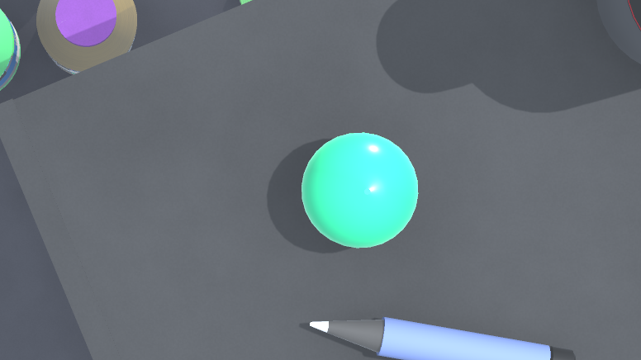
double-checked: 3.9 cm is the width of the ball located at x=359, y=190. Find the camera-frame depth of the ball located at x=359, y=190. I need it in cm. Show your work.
Actual size = 3.9 cm (from the question)
Opposite edges: (301, 190), (417, 190)
Size in pixels = 417 − 301 = 116 px
Focal length ≈ 1990 px
Distance = focal length × actual size ÷ size in pixels = 1990 × 3.9 ÷ 116 = 66.9 cm
